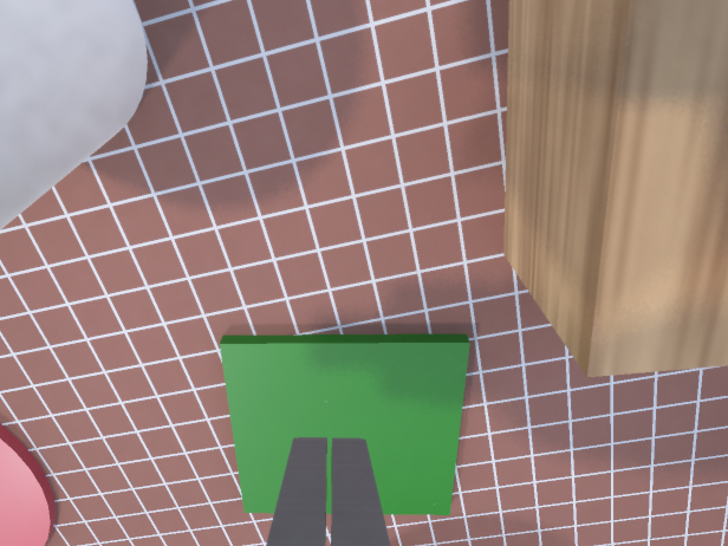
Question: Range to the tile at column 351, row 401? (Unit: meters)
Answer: 0.153 metres from the camera.

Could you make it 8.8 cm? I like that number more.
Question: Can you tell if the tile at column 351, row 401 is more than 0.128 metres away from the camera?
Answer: yes

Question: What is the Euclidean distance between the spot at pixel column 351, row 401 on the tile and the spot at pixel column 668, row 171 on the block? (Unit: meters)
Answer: Looks like 0.105 metres.

